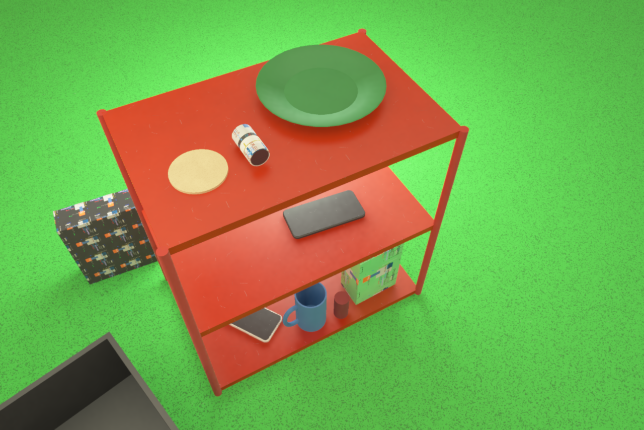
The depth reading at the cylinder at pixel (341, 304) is 114 centimeters.
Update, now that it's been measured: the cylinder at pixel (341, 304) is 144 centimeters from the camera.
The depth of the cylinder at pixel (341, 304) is 144 centimeters.
